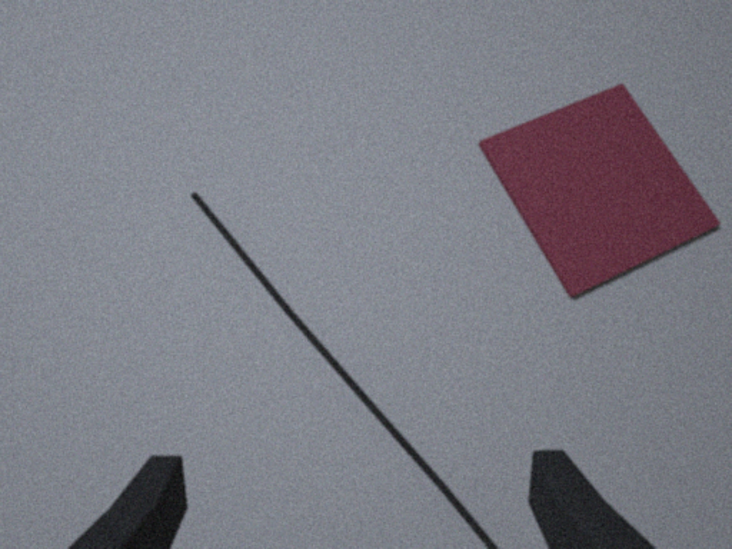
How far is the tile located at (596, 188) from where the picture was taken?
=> 26.9 cm
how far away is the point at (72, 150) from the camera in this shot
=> 25.9 cm
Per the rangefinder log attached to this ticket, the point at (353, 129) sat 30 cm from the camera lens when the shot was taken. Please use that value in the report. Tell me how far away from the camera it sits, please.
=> 30 cm
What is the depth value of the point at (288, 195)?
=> 28.5 cm
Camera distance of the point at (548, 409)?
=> 26.2 cm
